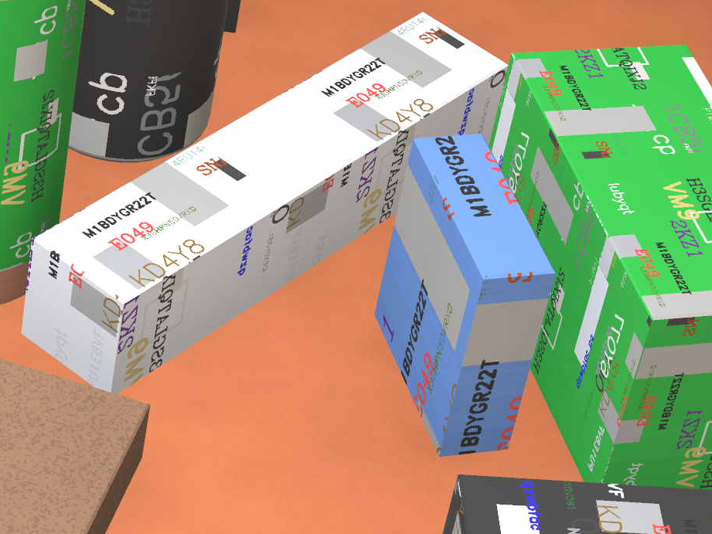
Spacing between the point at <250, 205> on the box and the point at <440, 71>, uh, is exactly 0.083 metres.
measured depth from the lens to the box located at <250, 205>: 0.708 metres
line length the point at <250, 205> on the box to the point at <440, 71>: 0.083 metres
